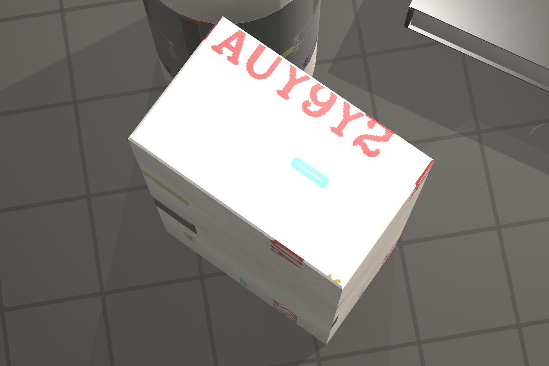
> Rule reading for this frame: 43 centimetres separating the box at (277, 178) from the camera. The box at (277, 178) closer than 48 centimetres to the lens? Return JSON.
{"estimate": true}
